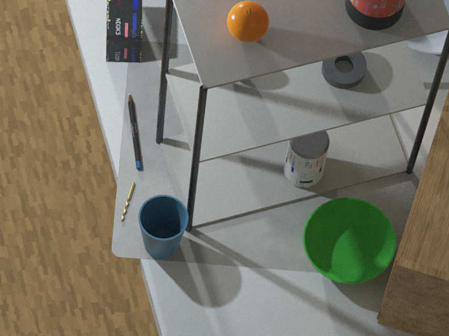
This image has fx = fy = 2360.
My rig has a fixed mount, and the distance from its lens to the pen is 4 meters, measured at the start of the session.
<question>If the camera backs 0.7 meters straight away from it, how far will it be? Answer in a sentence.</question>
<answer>Going by the figure you gave, it's 4.7 meters.</answer>
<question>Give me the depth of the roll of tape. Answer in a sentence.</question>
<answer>The depth is 3.78 meters.</answer>
